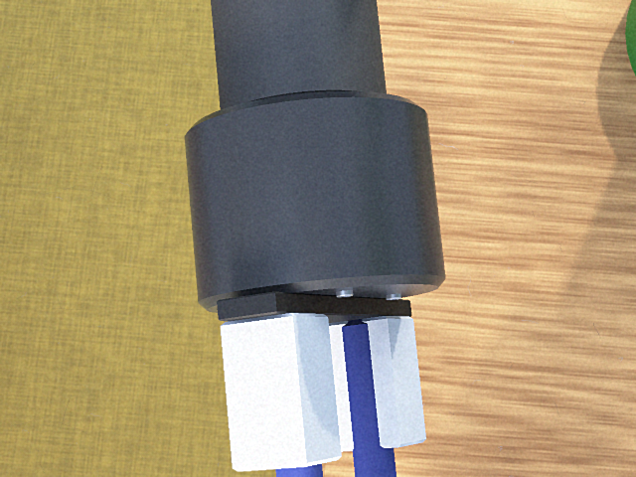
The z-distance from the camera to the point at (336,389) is 38 centimetres.
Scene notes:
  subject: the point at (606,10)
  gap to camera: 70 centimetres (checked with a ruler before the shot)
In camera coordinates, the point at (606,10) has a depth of 70 centimetres.
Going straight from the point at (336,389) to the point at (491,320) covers 28 centimetres.
